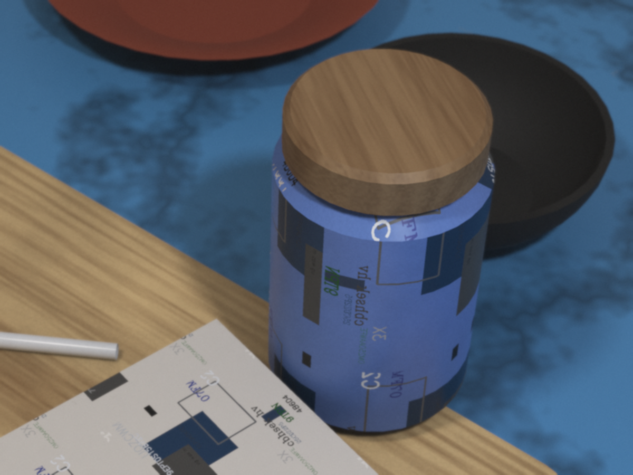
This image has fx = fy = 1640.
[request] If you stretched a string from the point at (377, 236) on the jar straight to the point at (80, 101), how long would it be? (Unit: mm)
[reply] 205
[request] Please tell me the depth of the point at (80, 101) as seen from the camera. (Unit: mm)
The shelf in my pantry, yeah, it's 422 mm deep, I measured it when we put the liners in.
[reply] 603
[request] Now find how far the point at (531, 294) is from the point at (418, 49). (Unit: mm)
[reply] 102
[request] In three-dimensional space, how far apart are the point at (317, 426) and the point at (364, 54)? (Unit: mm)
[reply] 107
